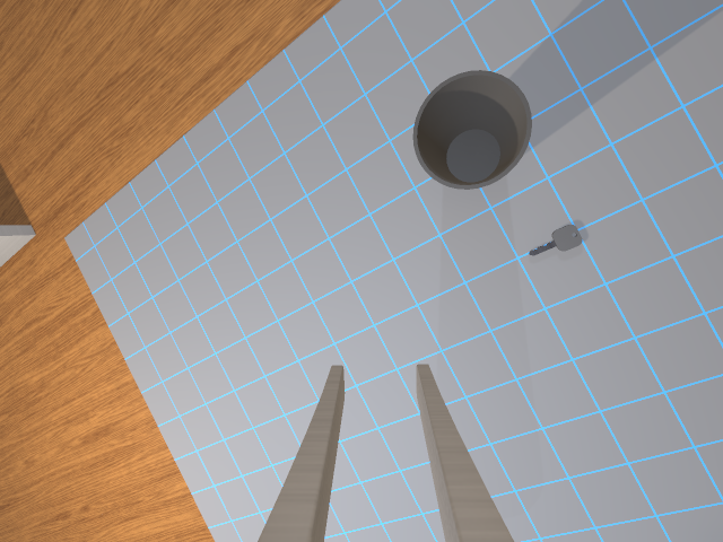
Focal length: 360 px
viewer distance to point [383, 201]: 38.7 centimeters
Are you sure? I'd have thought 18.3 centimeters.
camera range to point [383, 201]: 38.7 centimeters
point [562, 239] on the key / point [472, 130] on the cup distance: 13.3 centimeters
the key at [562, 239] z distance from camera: 33.5 centimeters
